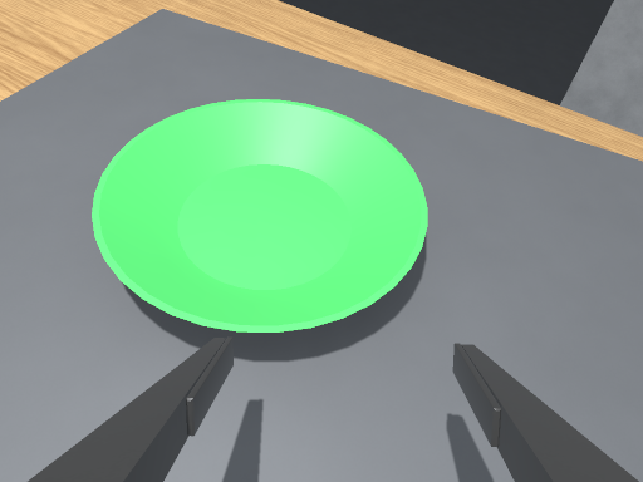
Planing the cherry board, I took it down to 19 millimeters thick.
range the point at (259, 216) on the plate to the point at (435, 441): 132 millimeters
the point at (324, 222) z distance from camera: 252 millimeters
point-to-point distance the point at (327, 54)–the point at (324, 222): 186 millimeters
